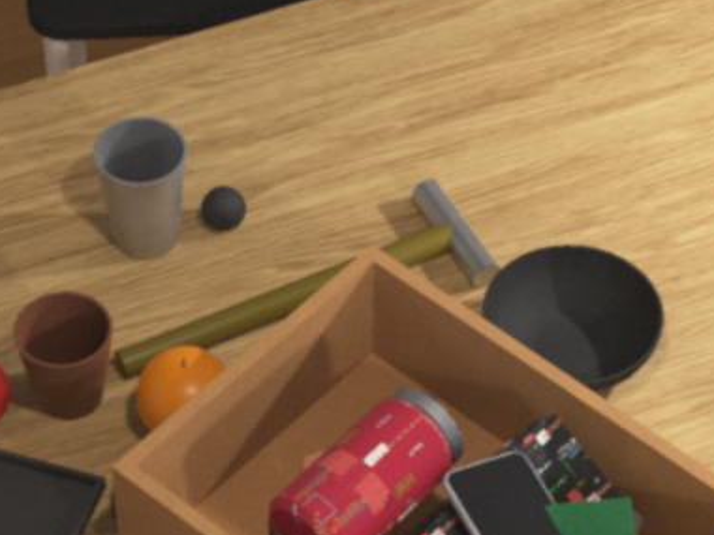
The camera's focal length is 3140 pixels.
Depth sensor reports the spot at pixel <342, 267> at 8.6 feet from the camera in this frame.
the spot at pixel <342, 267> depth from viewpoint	8.6 feet.
